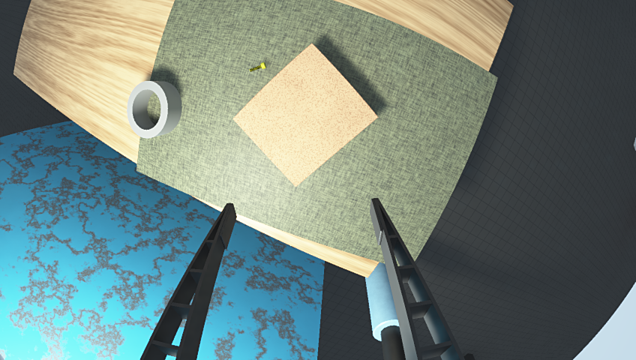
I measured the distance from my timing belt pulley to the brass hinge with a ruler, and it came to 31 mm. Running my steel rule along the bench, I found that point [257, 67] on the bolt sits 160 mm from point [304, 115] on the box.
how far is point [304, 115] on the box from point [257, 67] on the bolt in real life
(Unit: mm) 160 mm
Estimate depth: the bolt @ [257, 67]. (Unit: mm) 525 mm
